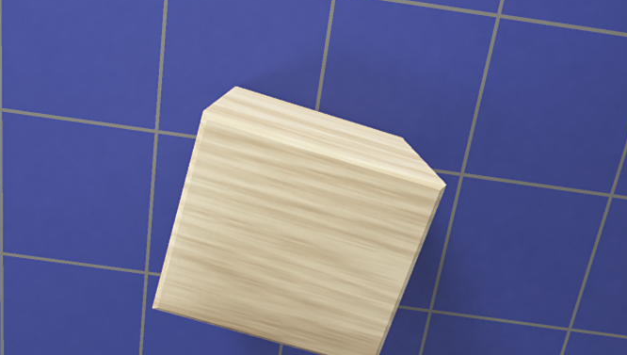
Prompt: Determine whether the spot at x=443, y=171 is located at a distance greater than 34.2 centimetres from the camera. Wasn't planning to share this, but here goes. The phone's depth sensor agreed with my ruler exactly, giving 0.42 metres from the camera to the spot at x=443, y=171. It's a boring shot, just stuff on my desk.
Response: Yes.

